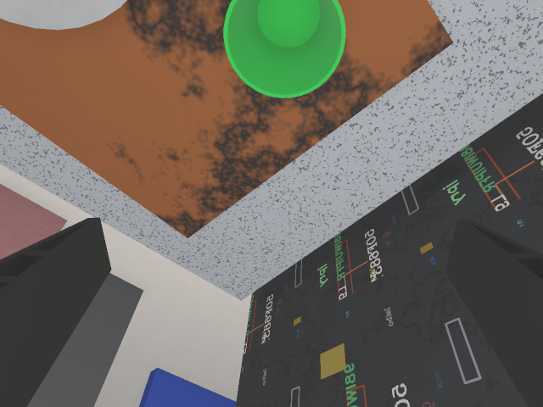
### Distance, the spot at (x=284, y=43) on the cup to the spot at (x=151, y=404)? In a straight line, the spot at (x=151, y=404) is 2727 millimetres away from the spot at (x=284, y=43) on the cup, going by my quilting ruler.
2727 millimetres

